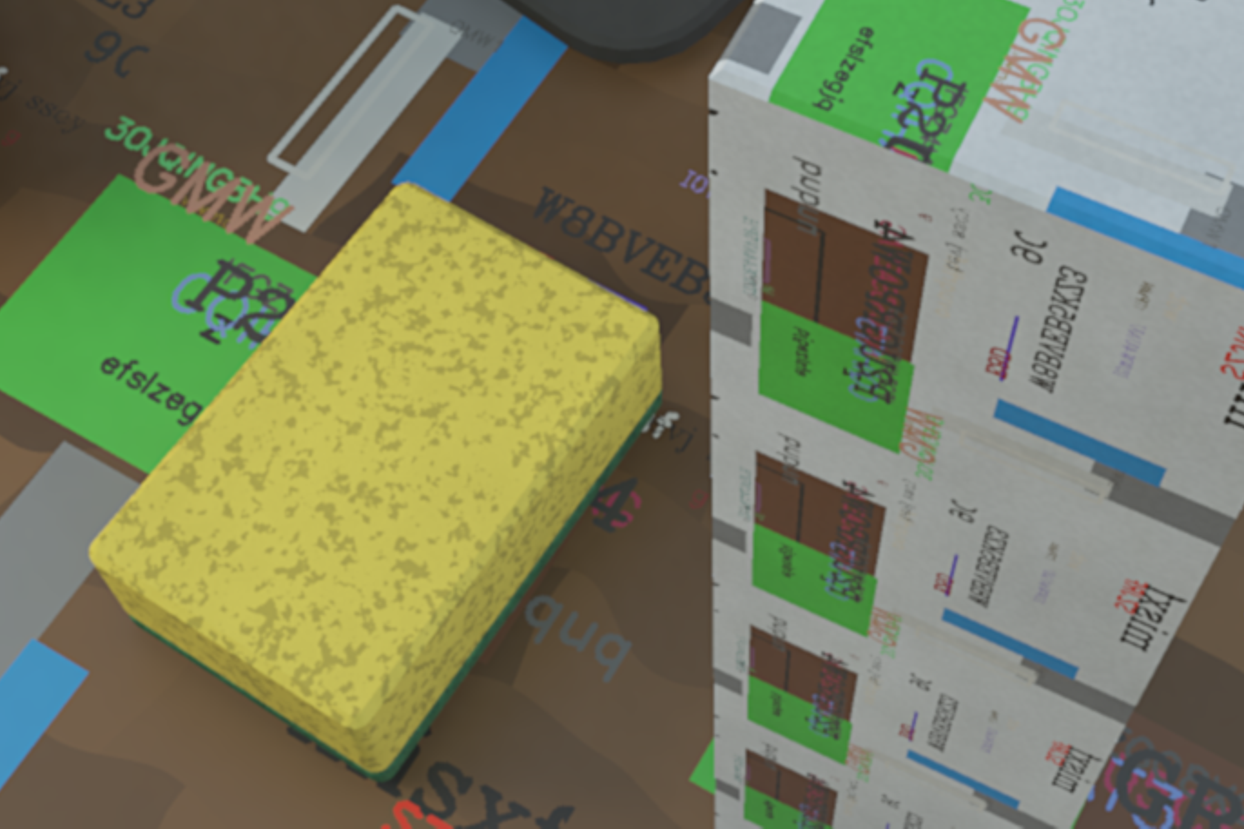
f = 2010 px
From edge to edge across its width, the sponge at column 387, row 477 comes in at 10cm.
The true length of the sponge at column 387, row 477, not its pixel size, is 14.5cm.
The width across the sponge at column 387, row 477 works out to 10cm.
